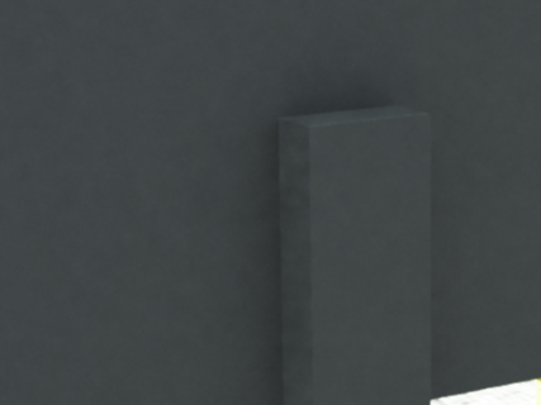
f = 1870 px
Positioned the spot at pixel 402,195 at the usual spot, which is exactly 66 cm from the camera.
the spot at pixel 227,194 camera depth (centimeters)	65.4
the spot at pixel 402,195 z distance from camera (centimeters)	66
